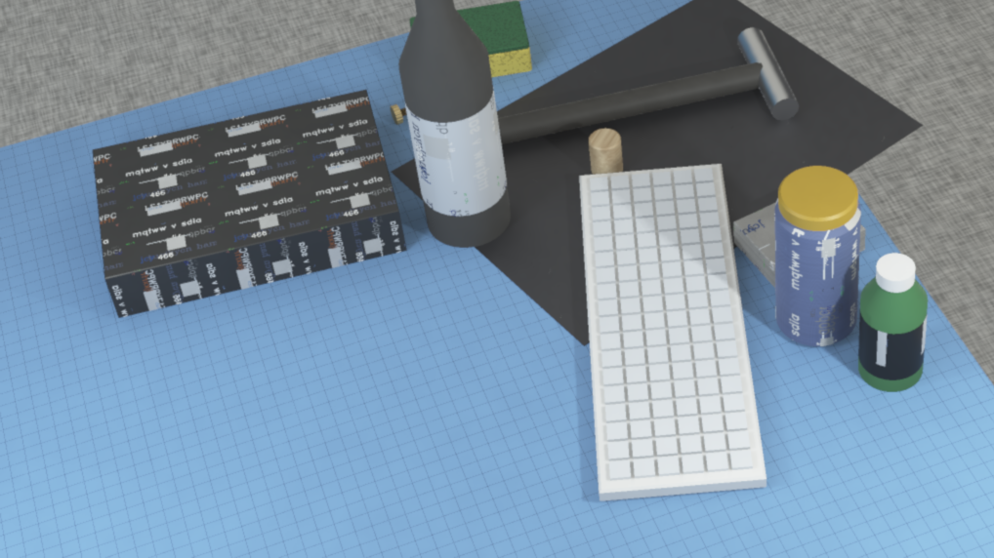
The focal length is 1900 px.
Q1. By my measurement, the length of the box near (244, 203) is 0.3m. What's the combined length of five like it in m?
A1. 1.5

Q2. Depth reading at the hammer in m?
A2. 2.12

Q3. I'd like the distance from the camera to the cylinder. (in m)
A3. 2.03

